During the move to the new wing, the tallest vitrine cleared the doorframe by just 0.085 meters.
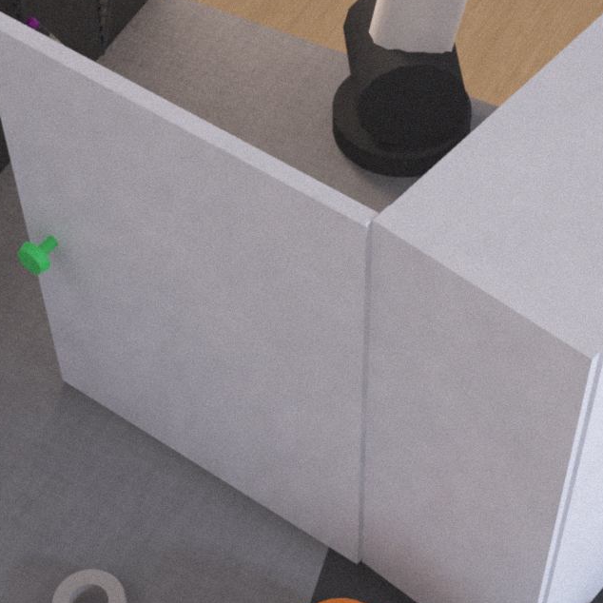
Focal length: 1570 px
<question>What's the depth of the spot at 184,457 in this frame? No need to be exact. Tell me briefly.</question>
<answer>1.39 meters or so.</answer>
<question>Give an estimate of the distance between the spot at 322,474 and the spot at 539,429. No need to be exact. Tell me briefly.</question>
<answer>roughly 0.29 meters</answer>
